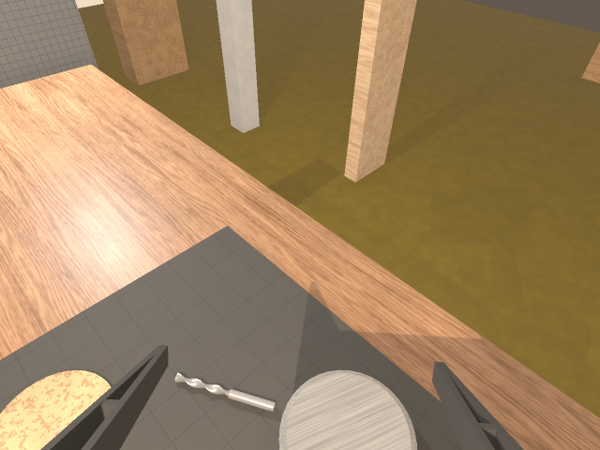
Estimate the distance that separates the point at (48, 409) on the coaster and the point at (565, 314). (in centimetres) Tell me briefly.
Somewhere around 154.7 cm.
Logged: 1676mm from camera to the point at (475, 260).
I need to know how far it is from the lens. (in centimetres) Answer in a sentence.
It's 167.6 cm.
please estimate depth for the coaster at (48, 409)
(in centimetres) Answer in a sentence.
It's 34.6 cm away.
